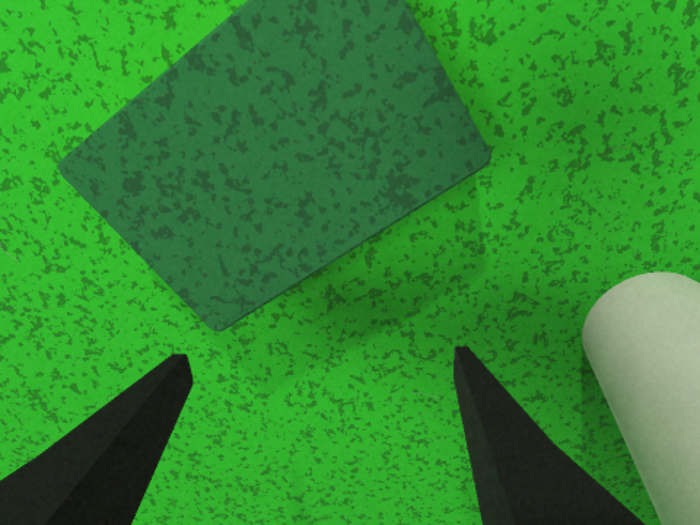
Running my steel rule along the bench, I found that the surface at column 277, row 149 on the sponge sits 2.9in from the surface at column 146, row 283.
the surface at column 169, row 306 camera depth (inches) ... 5.8
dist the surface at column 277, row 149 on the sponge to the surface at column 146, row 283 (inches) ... 2.9
